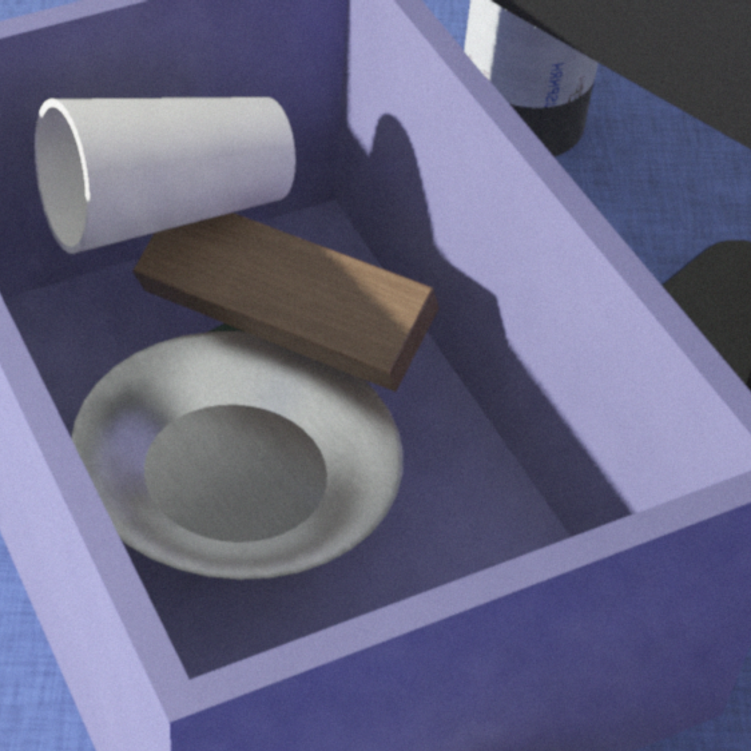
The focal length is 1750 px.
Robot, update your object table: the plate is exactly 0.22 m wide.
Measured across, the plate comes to 0.22 m.
